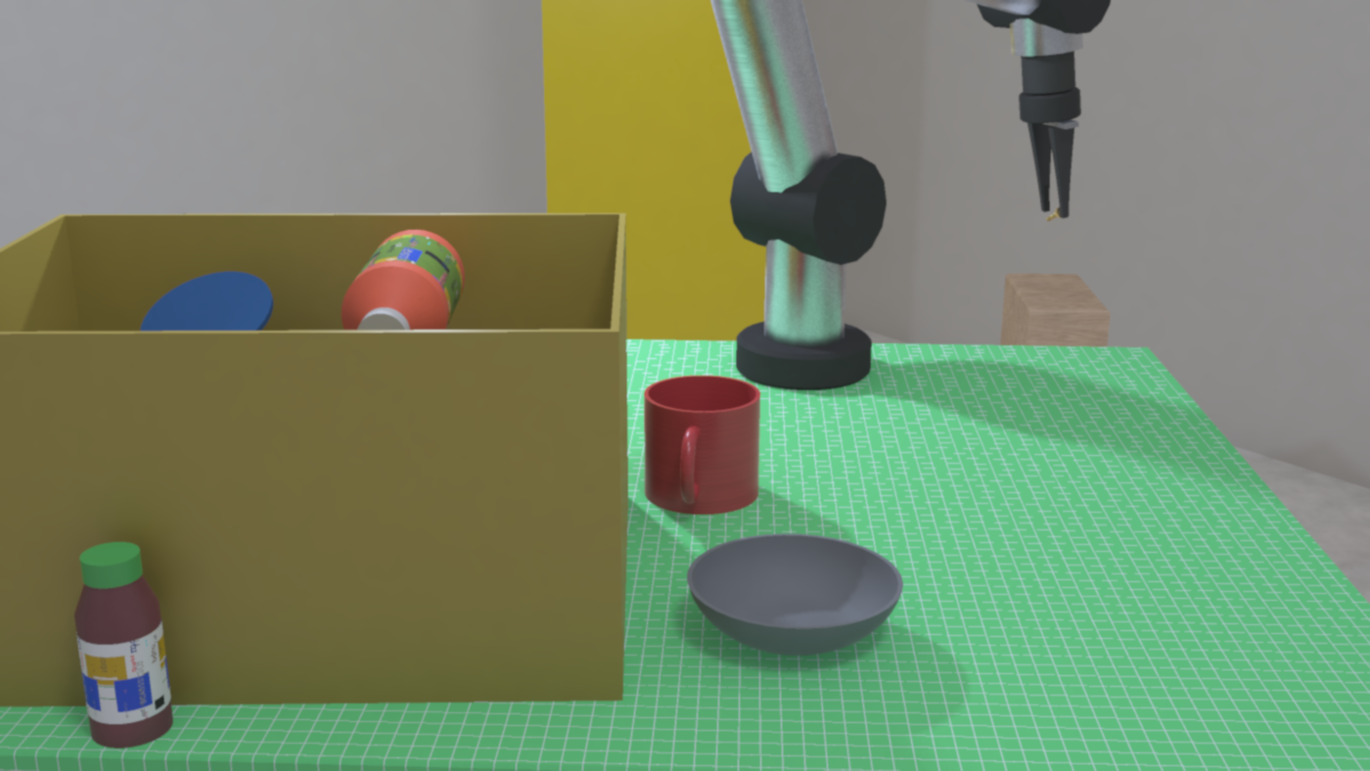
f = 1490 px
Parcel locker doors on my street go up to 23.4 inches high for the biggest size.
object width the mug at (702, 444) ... 3.4 inches
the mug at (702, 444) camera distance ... 42.9 inches
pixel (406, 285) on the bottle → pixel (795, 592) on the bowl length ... 12.5 inches
